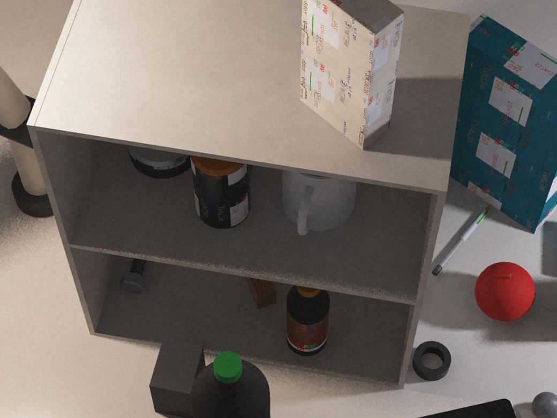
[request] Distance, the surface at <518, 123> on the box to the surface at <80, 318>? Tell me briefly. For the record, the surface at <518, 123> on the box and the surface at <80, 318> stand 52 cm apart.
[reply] Straight line: 52 cm.
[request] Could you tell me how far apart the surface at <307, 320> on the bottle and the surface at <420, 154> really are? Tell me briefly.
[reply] It comes to 30.6 cm.
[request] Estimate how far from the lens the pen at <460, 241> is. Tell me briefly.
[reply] That's 134.8 cm.
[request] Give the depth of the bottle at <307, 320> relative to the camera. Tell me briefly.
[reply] 120 cm from the camera.
